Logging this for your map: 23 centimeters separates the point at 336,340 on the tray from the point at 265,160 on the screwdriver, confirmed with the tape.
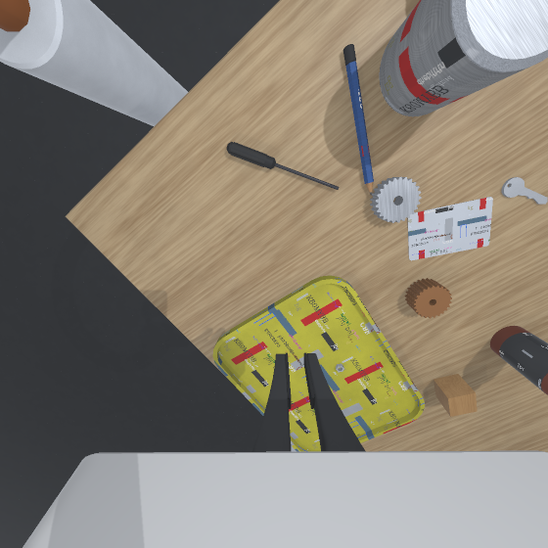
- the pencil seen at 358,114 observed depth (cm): 23
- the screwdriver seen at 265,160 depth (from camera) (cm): 24
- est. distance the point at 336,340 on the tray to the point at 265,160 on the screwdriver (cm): 23
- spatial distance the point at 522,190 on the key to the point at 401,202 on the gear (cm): 13
